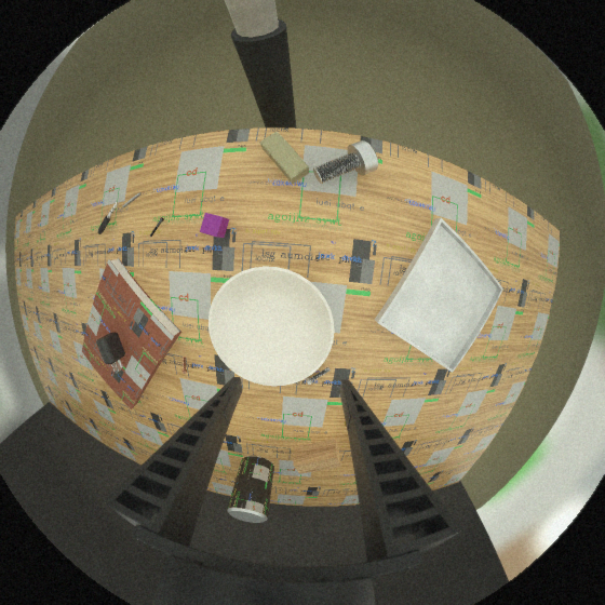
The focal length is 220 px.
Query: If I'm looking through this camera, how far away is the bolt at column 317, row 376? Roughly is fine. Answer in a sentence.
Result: The depth is 27 cm.
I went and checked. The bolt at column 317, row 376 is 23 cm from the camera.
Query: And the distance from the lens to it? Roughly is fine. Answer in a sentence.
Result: The depth is 23 cm.
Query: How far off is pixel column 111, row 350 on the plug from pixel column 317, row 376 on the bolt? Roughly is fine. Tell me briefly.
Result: 26 cm
